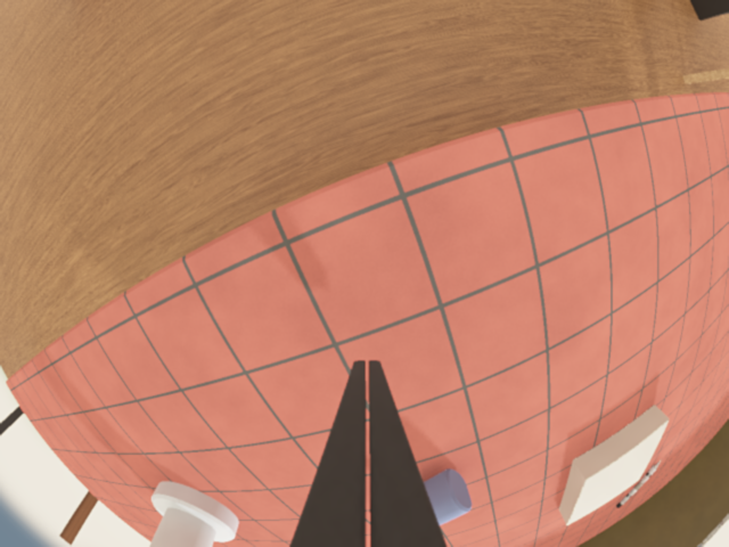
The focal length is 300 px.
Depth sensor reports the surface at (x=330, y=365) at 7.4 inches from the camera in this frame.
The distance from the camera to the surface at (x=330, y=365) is 7.4 inches.
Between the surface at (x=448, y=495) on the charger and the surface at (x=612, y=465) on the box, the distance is 8.7 inches.
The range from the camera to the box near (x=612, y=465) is 8 inches.
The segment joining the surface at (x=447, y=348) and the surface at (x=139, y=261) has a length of 71.5 inches.
